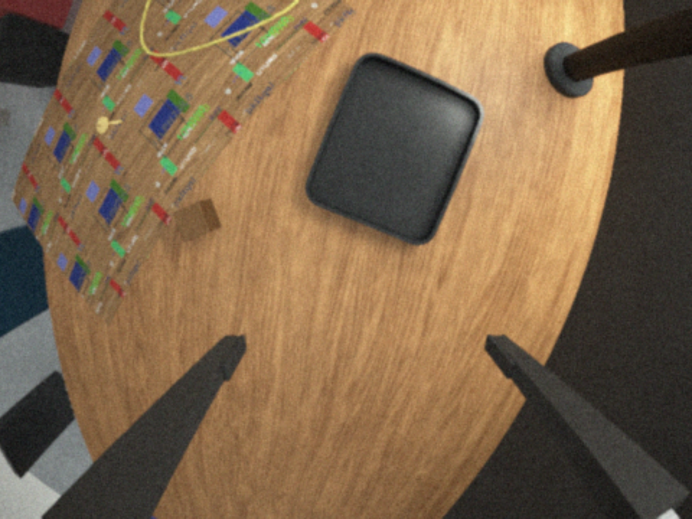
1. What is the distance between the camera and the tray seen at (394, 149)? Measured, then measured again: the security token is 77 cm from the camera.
The tray seen at (394, 149) is at a depth of 40 cm.
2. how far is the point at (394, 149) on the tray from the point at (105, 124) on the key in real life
The straight-line distance between the point at (105, 124) on the key and the point at (394, 149) on the tray is 45 cm.
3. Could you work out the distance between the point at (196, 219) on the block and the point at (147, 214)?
The Euclidean distance from the point at (196, 219) on the block to the point at (147, 214) measures 12 cm.
